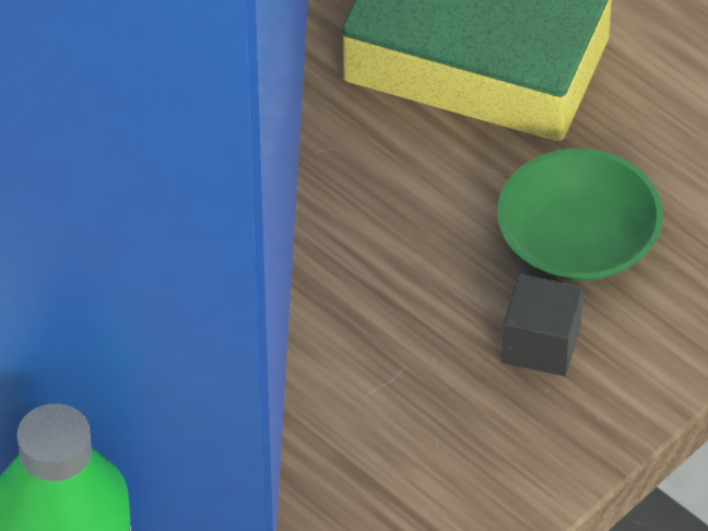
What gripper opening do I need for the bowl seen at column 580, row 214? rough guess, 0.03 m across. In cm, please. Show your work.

Depth ≈ 207.1 cm
Edges: (497, 214), (662, 214)
Span in pixels = 662 − 497 = 165 px
Focal length ≈ 4430 px
True span = depth × span in pixels ÷ focal length = 207.1 × 165 ÷ 4430 = 7.7 cm
